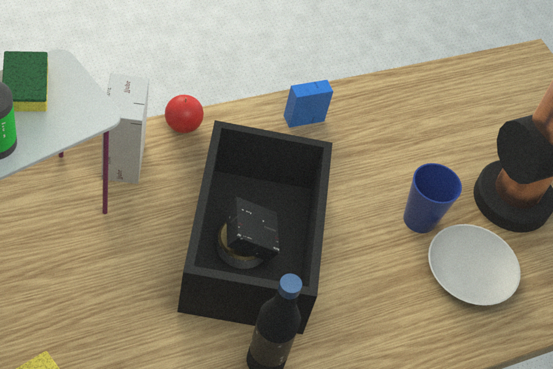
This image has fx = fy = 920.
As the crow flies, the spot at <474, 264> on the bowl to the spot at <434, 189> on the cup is 0.5 ft.
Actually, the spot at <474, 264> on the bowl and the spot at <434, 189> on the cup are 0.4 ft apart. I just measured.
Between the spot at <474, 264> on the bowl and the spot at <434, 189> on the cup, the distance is 0.4 ft.
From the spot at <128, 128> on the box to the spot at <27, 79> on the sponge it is 0.5 ft.
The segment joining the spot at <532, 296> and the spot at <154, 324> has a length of 1.7 ft.
